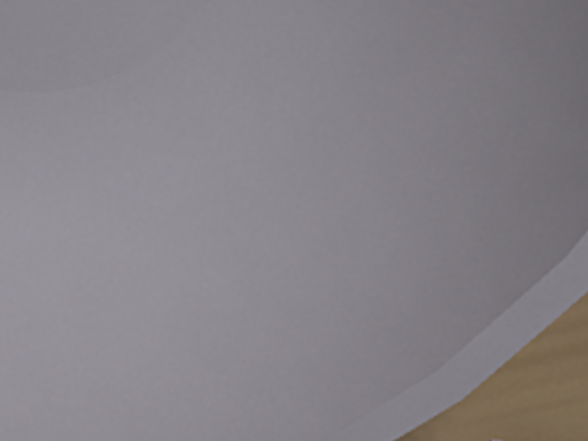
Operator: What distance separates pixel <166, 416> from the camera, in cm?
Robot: 7.7 cm
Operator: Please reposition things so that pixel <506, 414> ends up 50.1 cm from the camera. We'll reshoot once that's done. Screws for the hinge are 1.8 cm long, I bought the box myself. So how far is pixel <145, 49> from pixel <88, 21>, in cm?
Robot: 0.8 cm
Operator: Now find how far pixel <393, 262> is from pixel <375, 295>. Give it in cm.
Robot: 0.4 cm
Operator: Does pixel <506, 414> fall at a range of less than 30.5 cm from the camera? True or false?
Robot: true
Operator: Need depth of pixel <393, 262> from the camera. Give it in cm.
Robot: 7.8 cm
